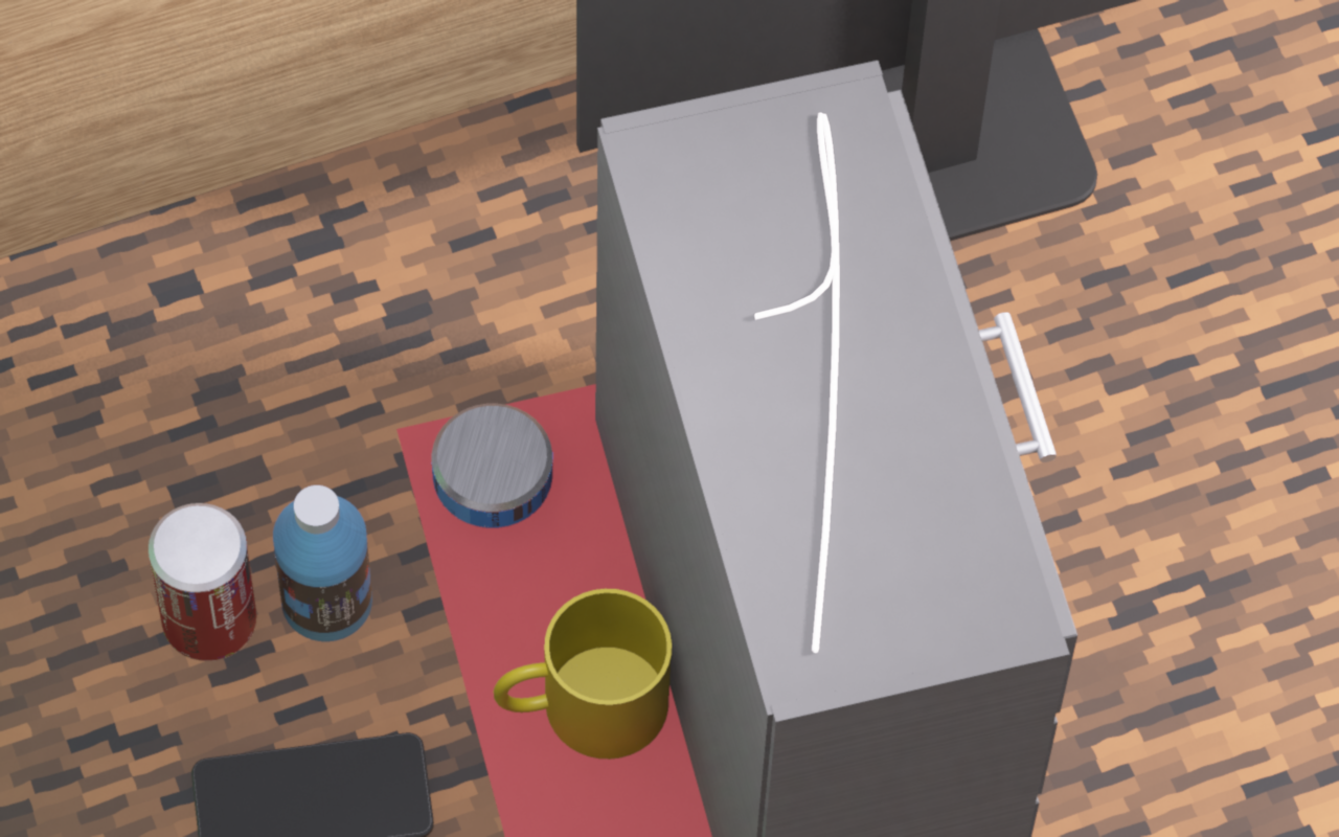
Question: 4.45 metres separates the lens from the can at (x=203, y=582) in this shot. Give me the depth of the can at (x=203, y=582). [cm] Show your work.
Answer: Distance = 445.0 cm (given)
There's nothing to calculate: the depth is 445.0 cm.
